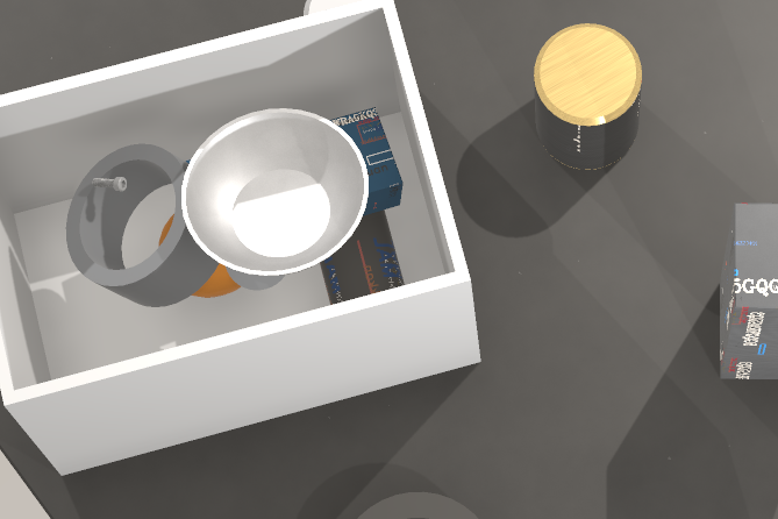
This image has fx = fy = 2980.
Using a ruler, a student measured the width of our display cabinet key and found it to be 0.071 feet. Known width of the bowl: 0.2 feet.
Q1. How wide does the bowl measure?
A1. 0.2 feet

